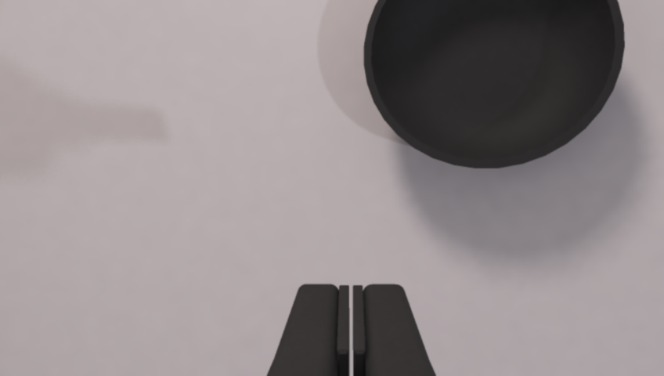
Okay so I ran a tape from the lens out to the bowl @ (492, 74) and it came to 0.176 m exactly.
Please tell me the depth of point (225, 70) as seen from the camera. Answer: 0.206 m from the camera.
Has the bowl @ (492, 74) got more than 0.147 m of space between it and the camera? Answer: Yes
